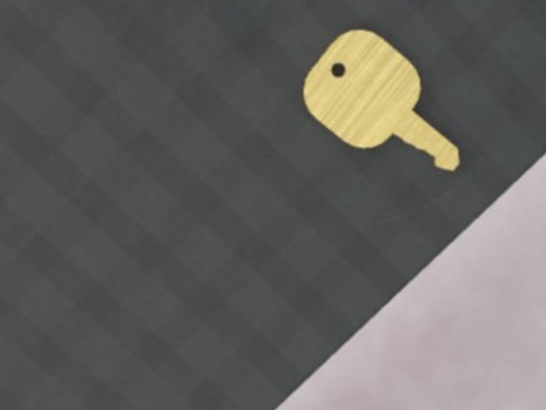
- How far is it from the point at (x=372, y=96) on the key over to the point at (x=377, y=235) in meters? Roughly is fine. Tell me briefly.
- Around 0.04 metres, point to point.
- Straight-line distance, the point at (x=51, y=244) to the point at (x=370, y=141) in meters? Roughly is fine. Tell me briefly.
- Somewhere around 0.09 metres.
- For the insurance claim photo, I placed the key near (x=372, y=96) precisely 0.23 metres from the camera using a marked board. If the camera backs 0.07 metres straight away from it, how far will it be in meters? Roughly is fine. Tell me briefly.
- That comes to 0.3 metres.
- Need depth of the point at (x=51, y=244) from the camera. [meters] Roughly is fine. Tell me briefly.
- The depth is 0.24 metres.
